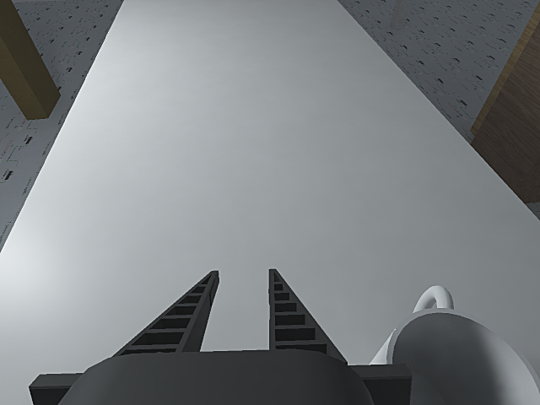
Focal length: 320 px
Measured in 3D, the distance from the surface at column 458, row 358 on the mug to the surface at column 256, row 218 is 9 in.
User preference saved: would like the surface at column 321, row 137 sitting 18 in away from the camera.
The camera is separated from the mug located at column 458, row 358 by 8 in.
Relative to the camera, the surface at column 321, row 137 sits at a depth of 19 in.
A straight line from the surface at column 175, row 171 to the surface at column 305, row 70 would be 14 in long.
